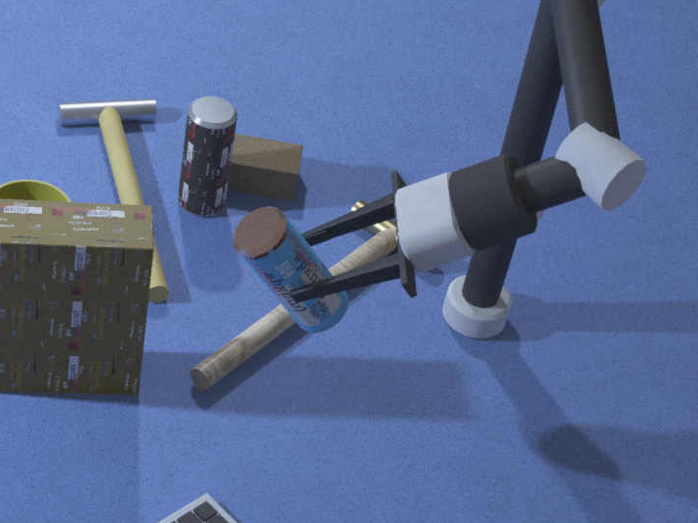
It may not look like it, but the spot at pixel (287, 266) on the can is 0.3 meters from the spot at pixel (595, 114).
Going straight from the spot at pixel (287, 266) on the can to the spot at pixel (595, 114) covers 0.3 meters.
